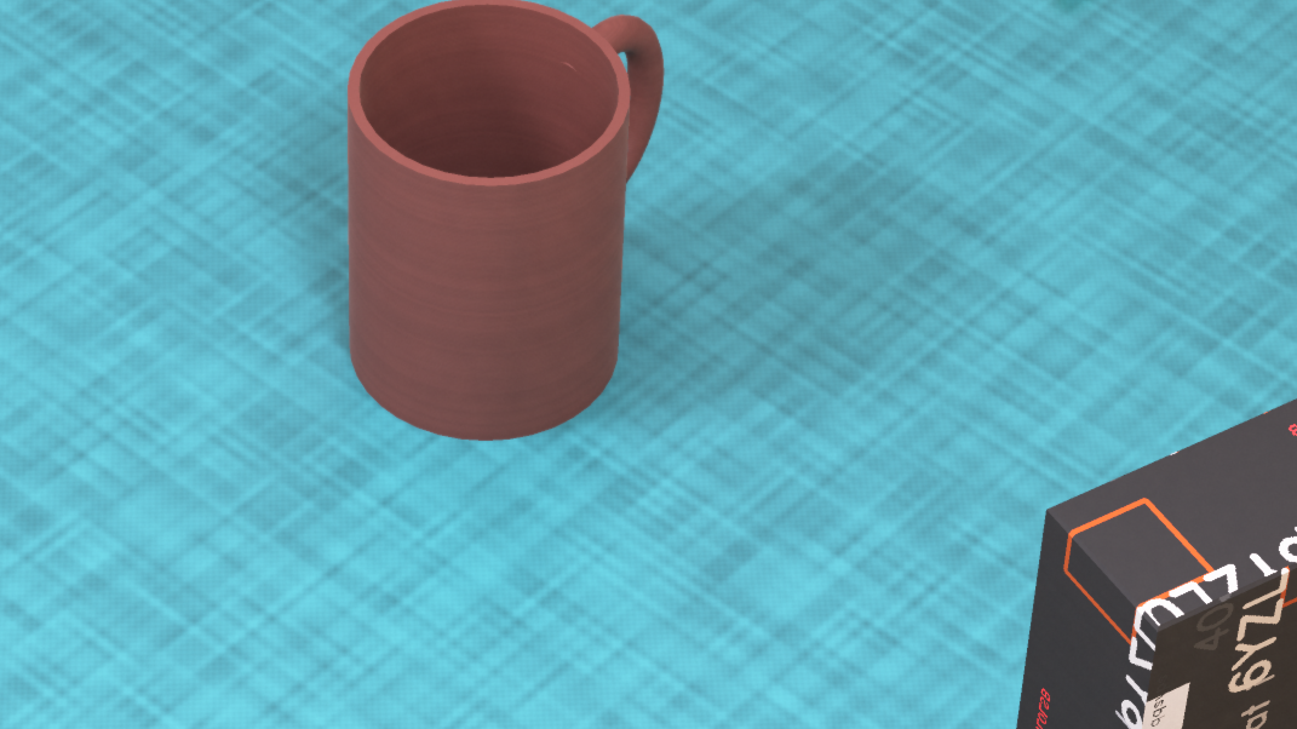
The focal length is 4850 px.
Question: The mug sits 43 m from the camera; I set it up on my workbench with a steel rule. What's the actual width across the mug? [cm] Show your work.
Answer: 43 m can't be right, so I'll go by the picture.
Depth: about 126.8 cm
Opposite edges: (348, 199), (622, 237)
Apparent size = sqrt((622 - 348)^2 + (237 - 199)^2) = 277 px
True size = depth * apparent size / focal length = 126.8 * 277 / 4850 = 7.2 cm
